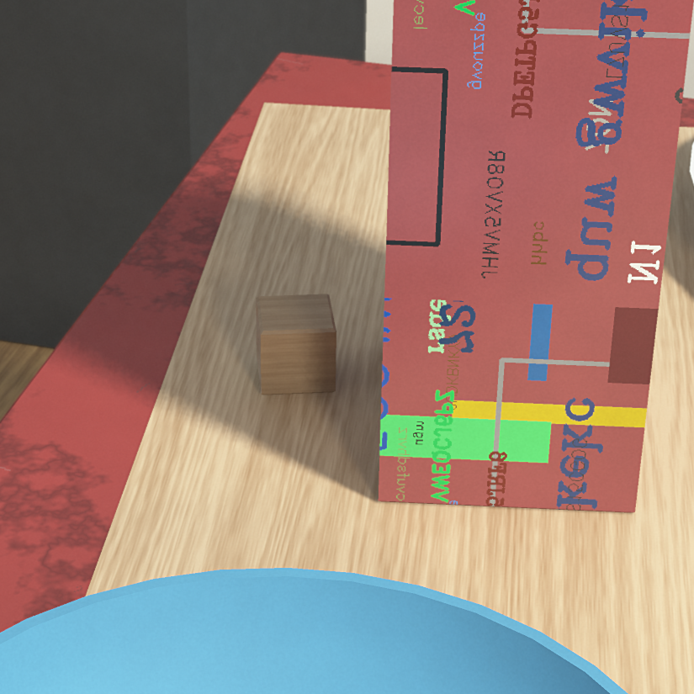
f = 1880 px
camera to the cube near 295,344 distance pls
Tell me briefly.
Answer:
It's about 53 centimeters away.
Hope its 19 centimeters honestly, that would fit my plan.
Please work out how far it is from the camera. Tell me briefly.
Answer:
Around 53 centimeters.
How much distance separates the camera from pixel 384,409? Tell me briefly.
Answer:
47 centimeters, roughly.
